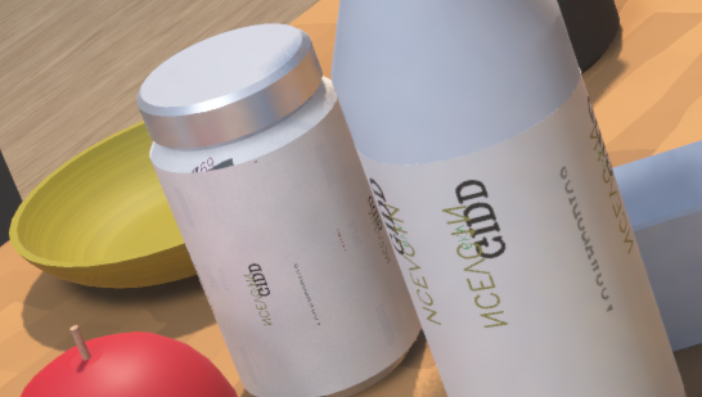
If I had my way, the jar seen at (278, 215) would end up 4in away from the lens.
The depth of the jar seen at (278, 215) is 31in.
